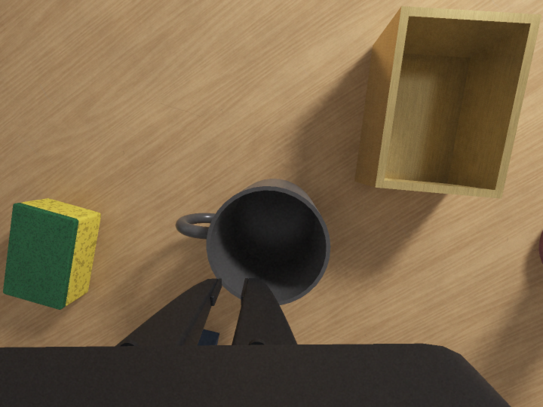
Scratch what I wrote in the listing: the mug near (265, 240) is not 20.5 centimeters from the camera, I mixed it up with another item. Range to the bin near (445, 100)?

Roughly 25.5 centimeters from the viewpoint.

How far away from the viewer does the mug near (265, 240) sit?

I'd say 28.4 centimeters.

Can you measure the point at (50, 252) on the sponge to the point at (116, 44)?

It's about 21.1 centimeters.

